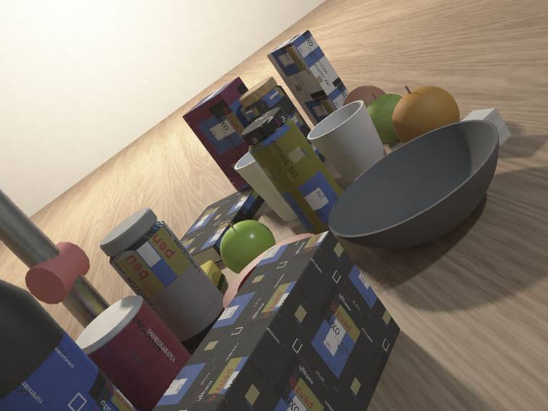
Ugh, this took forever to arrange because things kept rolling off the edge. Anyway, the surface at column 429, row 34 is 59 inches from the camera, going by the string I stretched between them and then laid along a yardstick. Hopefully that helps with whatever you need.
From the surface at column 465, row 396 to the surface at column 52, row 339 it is 12.4 inches.
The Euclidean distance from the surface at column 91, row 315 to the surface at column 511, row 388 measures 28 inches.
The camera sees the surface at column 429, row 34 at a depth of 59 inches.
